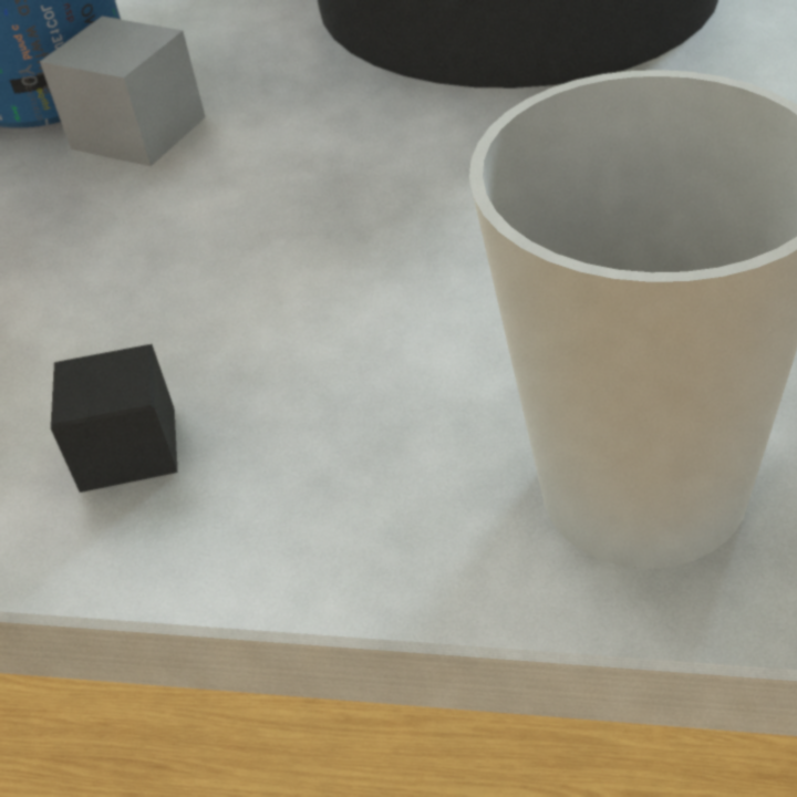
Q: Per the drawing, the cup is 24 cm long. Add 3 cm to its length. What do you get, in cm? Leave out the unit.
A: 27
